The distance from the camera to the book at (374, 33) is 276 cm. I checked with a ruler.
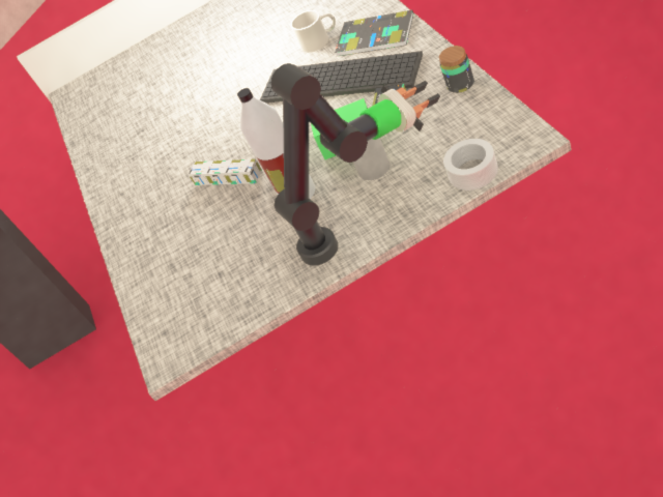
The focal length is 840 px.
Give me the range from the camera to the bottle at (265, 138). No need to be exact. 219 cm
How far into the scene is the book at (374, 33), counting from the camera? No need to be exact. 276 cm
